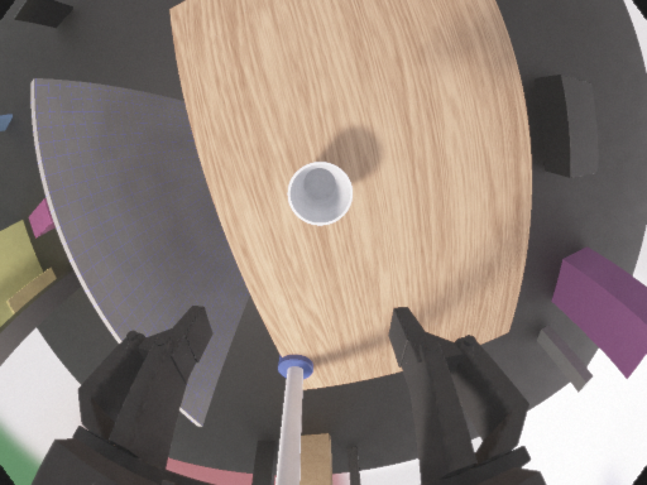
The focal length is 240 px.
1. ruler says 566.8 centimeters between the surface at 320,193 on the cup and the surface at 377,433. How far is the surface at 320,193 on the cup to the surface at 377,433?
566.8 centimeters
